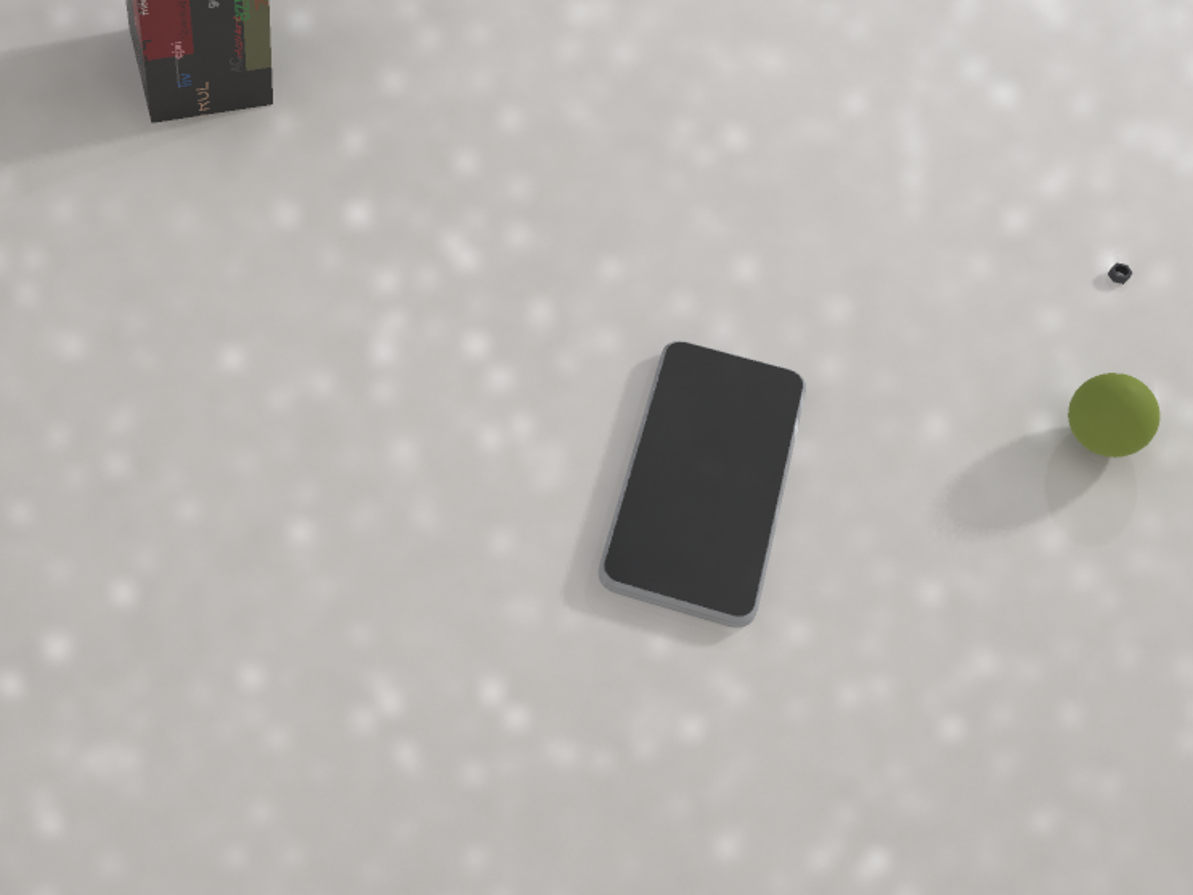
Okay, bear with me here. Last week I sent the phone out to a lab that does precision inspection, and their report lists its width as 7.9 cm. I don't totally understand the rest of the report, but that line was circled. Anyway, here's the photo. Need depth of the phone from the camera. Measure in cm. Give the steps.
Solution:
Physical span = 7.9 cm (as stated)
Edge pixels: (629, 463), (780, 503)
Span in the image = sqrt((780 - 629)^2 + (503 - 463)^2) = 156 px
Focal length: about 1670 px
Distance = focal length * physical span / span in the image = 1670 * 7.9 / 156 = 84.6 cm
